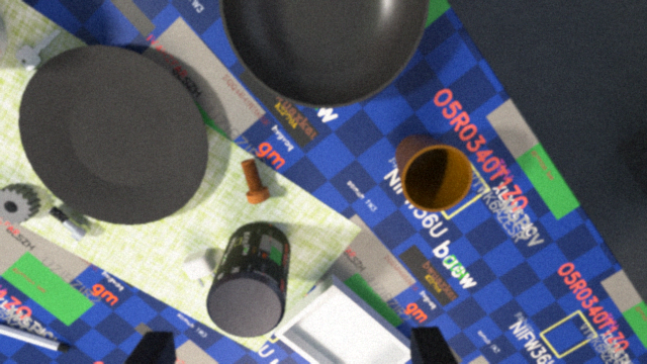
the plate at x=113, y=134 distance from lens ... 42.2 centimeters
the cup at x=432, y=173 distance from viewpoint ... 43.3 centimeters
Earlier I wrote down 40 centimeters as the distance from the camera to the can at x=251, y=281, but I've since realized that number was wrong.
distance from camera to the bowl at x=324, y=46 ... 39.7 centimeters
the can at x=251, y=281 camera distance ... 36.5 centimeters
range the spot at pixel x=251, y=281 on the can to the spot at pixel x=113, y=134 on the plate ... 21.4 centimeters
